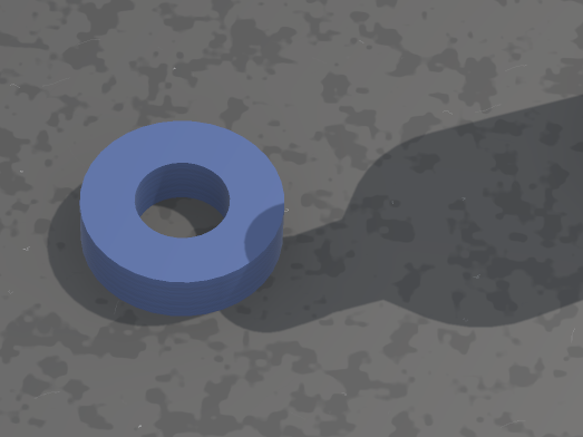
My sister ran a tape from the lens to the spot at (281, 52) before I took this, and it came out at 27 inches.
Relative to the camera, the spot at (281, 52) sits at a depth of 27 inches.
